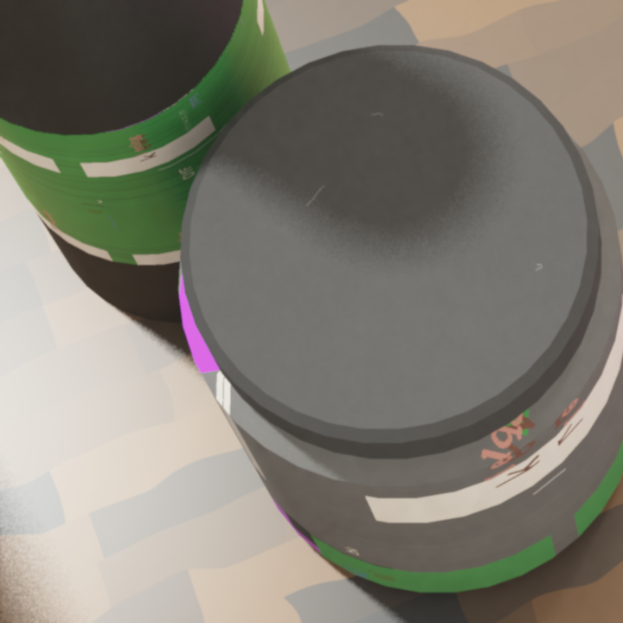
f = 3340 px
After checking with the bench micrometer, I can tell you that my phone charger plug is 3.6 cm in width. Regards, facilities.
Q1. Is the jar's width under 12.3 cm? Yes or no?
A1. Yes.

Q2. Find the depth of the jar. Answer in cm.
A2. It's about 59.4 cm away.

